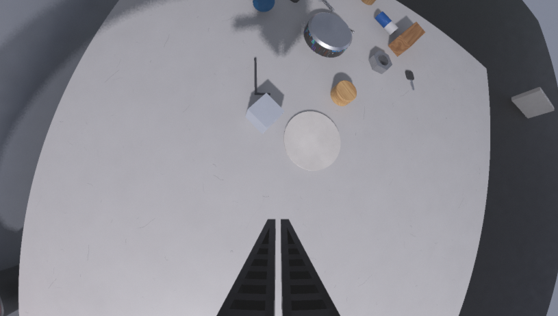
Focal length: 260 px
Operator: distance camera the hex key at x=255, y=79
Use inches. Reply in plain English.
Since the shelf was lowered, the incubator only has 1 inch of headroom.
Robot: The camera sees the hex key at x=255, y=79 at a depth of 15.5 inches.
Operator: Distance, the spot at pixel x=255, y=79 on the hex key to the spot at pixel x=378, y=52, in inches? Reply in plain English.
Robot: The vector from the spot at pixel x=255, y=79 on the hex key to the spot at pixel x=378, y=52 has a length of 9.7 inches.
